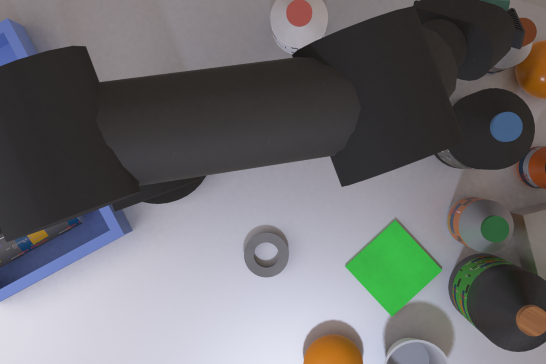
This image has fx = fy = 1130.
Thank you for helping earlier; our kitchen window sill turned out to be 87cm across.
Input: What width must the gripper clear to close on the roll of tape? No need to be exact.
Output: That'd be about 6cm.
